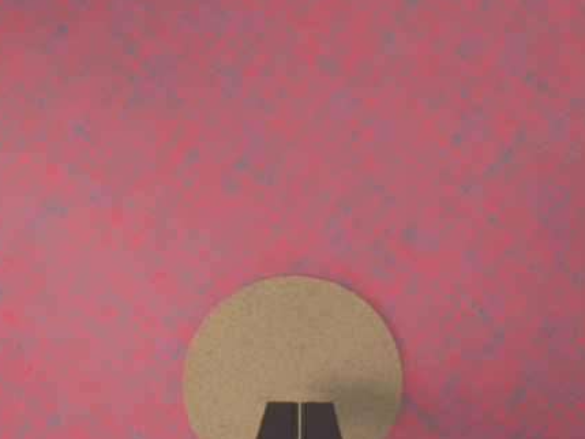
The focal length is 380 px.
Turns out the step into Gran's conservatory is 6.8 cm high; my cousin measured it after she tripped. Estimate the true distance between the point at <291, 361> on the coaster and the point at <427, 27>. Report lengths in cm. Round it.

14 cm.

